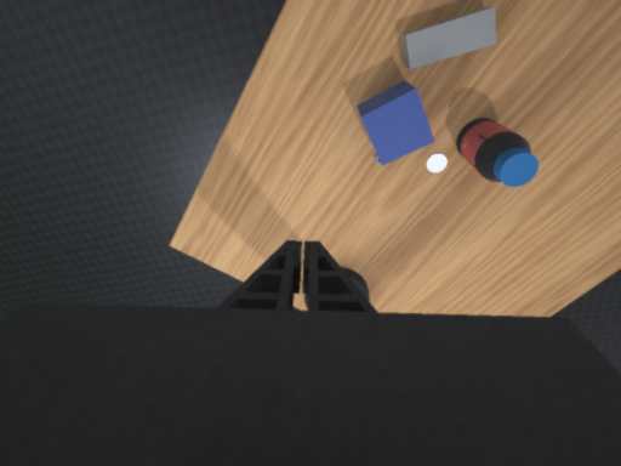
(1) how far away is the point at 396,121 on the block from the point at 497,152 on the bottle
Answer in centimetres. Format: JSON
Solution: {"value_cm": 9}
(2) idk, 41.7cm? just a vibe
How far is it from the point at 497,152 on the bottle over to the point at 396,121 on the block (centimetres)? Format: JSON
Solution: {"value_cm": 9}
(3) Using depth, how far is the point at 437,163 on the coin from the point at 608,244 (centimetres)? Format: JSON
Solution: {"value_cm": 25}
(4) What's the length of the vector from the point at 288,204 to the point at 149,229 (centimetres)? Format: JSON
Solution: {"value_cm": 95.9}
